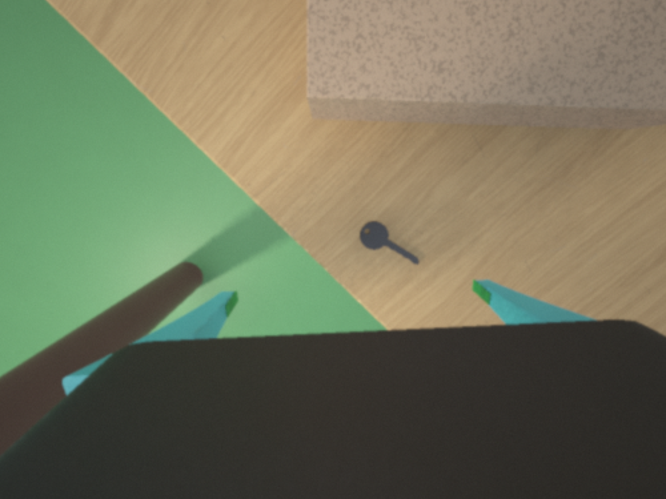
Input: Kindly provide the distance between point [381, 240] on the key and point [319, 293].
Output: I'd say 710 mm.
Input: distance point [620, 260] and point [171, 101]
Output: About 342 mm, straight-line.
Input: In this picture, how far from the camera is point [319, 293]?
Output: It's about 911 mm away.
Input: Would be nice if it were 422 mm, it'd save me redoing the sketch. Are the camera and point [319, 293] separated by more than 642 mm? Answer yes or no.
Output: Yes
